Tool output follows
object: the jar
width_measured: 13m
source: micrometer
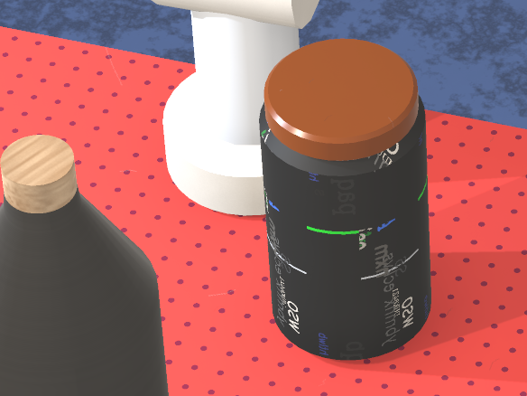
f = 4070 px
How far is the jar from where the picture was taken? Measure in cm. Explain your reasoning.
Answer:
13m can't be right, so I'll go by the picture.
Real size: about 7.8 cm
Endpoints: (264, 202), (427, 196)
Size in pixels = sqrt((427 - 264)^2 + (202 - 196)^2) = 163 px
Distance from the camera = focal length * real size / size in pixels = 4070 * 7.8 / 163 = 194.8 cm
